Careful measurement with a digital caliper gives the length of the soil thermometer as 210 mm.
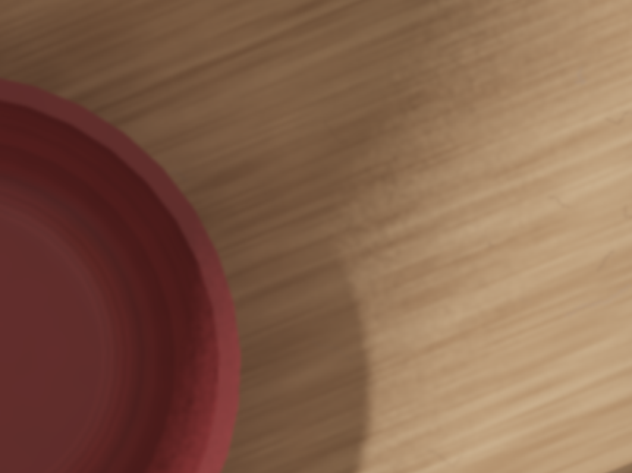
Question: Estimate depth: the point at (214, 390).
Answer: About 666 mm

